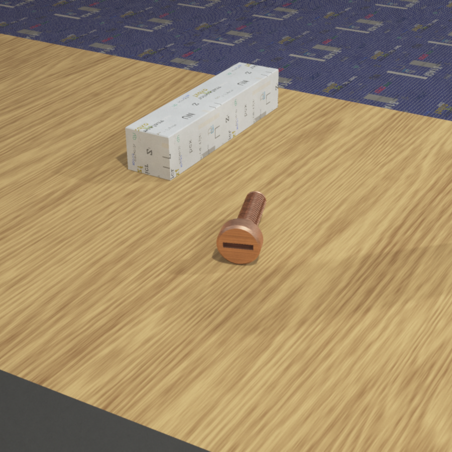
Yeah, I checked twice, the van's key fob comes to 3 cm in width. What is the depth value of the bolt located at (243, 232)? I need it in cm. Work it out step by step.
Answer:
Actual size ≈ 2.4 cm
Edge pixels: (228, 221), (262, 233)
Size in the image = sqrt((262 - 228)^2 + (233 - 221)^2) = 36 px
Focal length ≈ 900 px
Distance from the camera = focal length * actual size / size in the image = 900 * 2.4 / 36 = 60.0 cm
